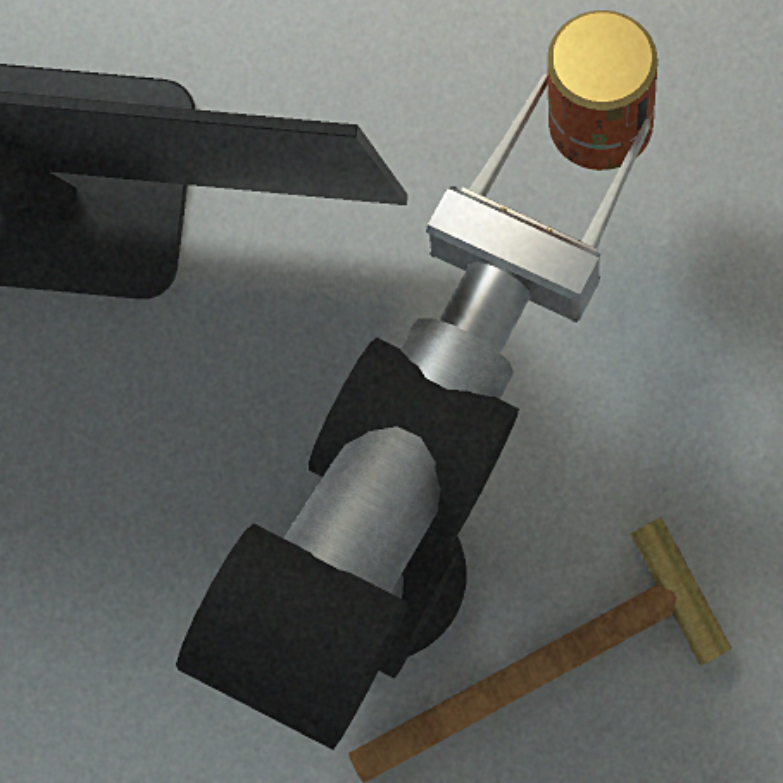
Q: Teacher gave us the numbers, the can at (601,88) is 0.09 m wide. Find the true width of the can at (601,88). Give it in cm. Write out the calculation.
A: True size ~ 9.0 cm (from the question)
So the width is 9.0 cm.
